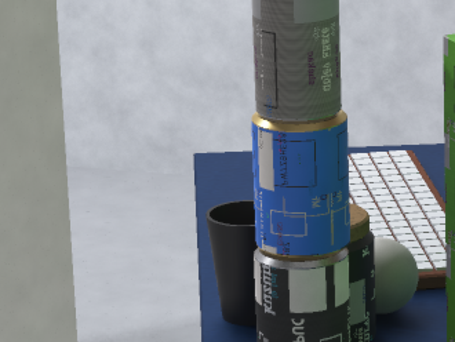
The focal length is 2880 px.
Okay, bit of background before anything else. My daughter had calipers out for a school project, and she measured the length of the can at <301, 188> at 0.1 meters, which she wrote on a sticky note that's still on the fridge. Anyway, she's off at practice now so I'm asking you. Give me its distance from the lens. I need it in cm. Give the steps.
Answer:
Physical size ≈ 10.0 cm, as given
Opposite edges: (299, 124), (303, 259)
Apparent size = sqrt((303 - 299)^2 + (259 - 124)^2) = 135 px
Depth = focal length * physical size / apparent size = 2880 * 10.0 / 135 = 213.3 cm
